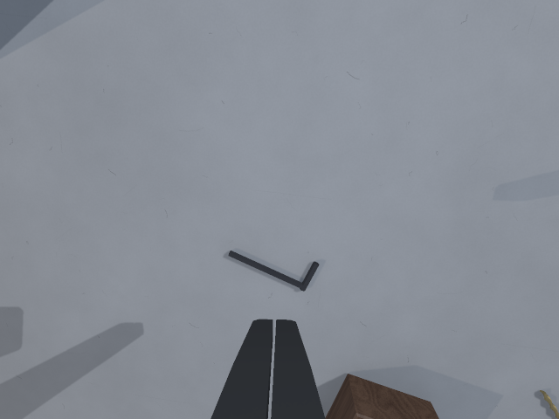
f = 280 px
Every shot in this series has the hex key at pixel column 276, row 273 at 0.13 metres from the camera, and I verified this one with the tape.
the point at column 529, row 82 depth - 0.11 metres.
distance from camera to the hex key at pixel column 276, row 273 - 0.13 metres.
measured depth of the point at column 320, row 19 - 0.11 metres.
